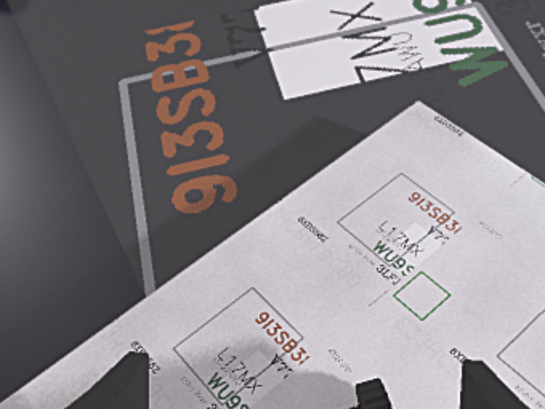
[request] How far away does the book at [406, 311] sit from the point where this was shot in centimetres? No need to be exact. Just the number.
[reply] 18
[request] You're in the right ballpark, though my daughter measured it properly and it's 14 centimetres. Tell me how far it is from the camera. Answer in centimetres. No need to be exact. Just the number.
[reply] 14
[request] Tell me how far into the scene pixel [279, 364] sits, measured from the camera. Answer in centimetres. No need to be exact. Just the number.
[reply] 14
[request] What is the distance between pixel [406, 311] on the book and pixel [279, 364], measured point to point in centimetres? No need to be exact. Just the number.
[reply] 3
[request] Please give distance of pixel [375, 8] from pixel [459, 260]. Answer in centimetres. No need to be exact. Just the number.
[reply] 12
